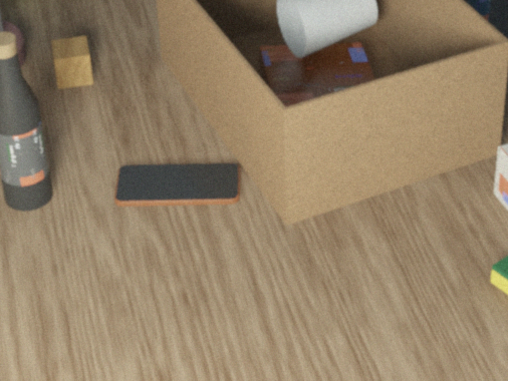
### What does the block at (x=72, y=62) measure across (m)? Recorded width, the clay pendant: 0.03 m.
0.05 meters

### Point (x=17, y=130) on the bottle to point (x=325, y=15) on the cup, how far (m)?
0.45 meters

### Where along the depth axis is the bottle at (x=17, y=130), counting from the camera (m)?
1.63 meters

